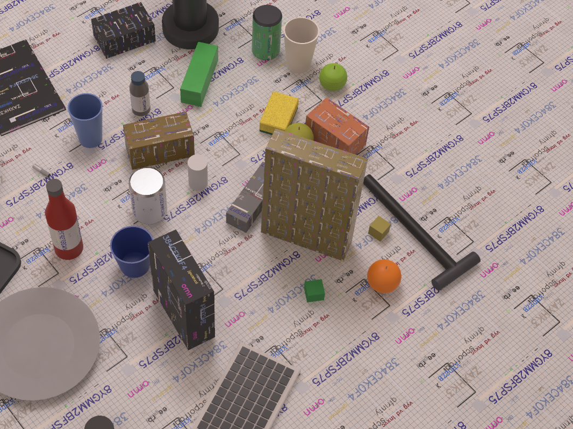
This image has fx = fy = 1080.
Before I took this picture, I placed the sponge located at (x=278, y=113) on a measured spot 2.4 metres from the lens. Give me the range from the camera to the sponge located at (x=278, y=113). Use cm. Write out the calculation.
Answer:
Distance ~ 240.0 cm (as stated)
No estimate is needed, so the answer is 240.0 cm.
